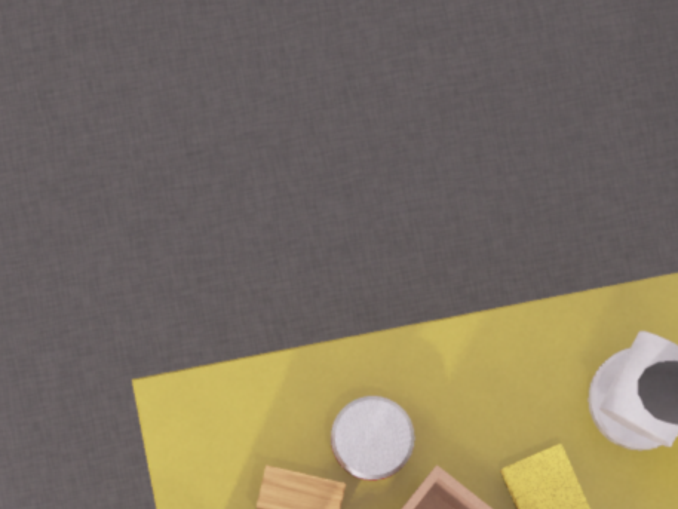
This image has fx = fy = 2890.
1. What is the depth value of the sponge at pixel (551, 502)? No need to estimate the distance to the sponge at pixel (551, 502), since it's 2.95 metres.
2.95 metres
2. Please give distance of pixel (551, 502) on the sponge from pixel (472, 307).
~0.83 metres
